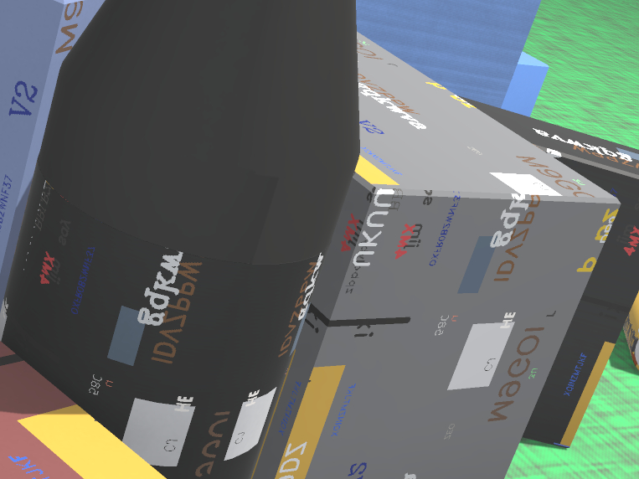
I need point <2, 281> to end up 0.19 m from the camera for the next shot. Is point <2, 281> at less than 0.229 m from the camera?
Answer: no
